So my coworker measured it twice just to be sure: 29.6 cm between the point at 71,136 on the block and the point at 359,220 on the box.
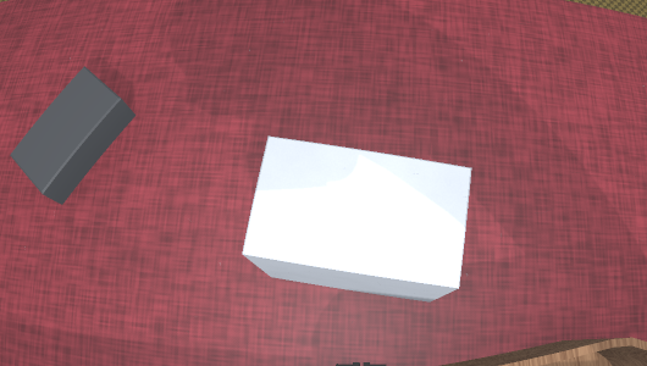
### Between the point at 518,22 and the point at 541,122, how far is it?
Straight line: 12.3 cm.

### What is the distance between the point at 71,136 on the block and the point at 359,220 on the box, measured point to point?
29.6 cm

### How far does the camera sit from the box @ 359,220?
30.2 cm.

